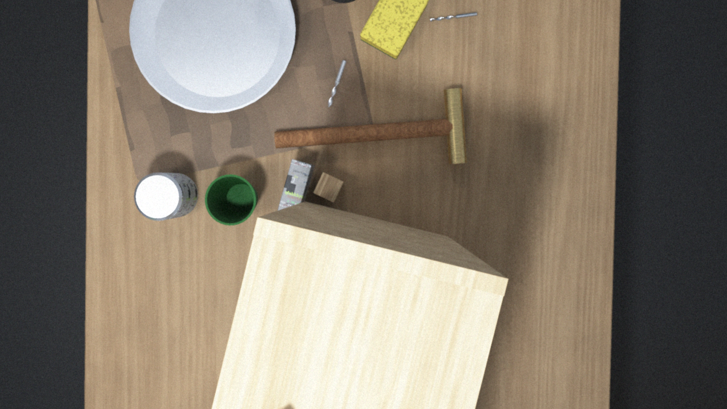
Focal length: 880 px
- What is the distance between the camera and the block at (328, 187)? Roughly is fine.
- ~128 centimetres.
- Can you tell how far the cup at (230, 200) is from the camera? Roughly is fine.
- ~132 centimetres.
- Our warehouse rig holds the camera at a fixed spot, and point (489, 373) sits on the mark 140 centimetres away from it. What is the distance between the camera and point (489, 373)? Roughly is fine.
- 140 centimetres.
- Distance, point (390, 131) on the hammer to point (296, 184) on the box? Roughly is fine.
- ~17 centimetres.
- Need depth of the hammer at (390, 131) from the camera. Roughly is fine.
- ~136 centimetres.
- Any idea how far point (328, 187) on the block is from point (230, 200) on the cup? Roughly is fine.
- ~16 centimetres.
